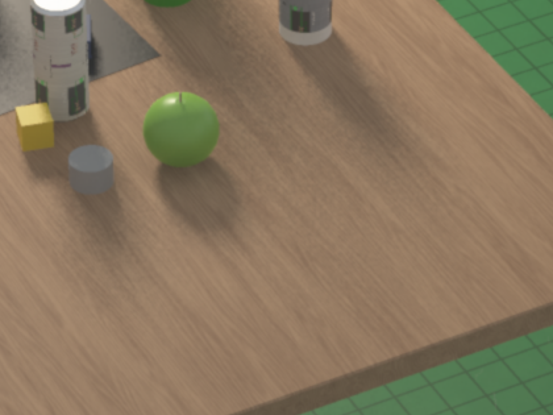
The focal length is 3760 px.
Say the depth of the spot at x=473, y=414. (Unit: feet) 14.8 ft
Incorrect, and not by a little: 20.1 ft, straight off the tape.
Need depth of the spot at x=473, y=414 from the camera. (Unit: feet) 20.1 ft
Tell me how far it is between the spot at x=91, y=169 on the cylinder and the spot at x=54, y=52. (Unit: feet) 0.6 ft
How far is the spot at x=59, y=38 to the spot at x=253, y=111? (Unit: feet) 1 ft
